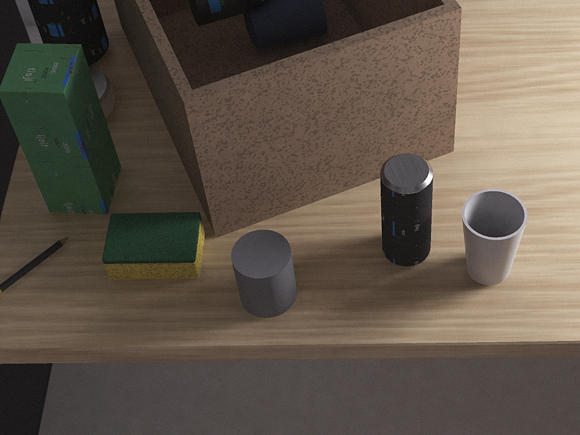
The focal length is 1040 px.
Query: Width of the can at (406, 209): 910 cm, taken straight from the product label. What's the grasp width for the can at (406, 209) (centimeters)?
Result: Roughly 5.2 cm. The 910 cm figure must have the wrong number or unit.
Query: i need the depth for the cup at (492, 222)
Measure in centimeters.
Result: Approximately 110.3 cm.
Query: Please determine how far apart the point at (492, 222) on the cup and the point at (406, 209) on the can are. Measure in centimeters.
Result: Approximately 11 cm.
